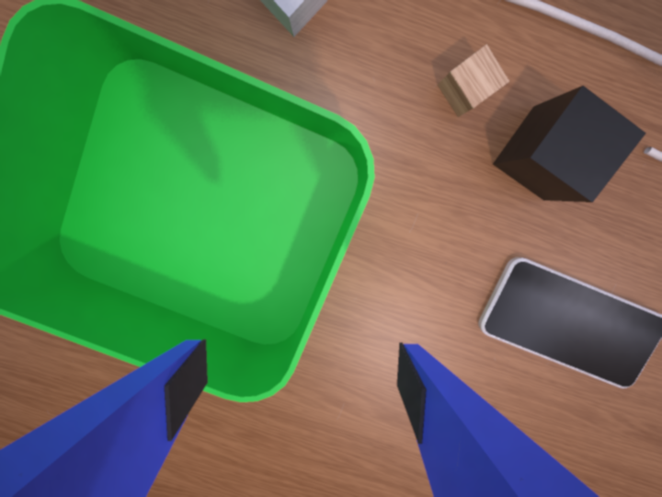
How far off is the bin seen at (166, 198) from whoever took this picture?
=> The camera is 26 cm from the bin seen at (166, 198).
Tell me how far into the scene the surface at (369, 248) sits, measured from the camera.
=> Looks like 26.9 cm.
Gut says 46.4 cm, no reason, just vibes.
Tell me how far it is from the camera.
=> About 26.9 cm from the camera.
